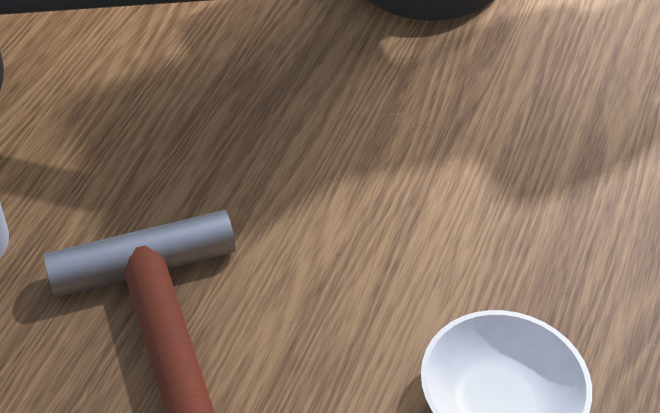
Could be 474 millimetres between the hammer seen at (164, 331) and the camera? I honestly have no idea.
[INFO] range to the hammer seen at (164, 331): 603 millimetres
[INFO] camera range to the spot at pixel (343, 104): 762 millimetres
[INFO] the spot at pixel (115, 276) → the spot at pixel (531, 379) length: 245 millimetres
